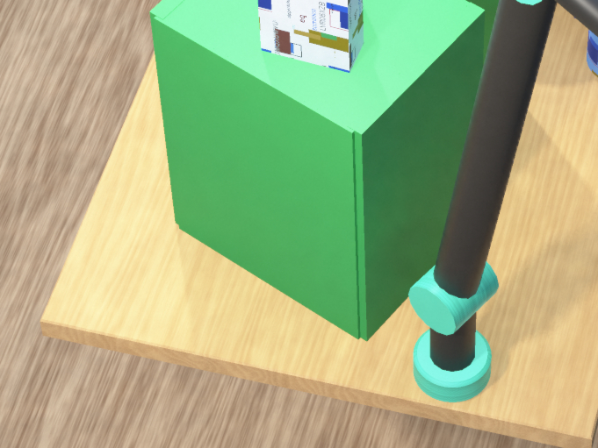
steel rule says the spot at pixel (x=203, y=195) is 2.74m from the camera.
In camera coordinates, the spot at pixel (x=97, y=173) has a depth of 4.03m.
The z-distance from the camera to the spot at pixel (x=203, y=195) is 2.74m.
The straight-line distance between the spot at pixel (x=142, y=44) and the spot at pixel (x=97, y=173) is 0.28m.
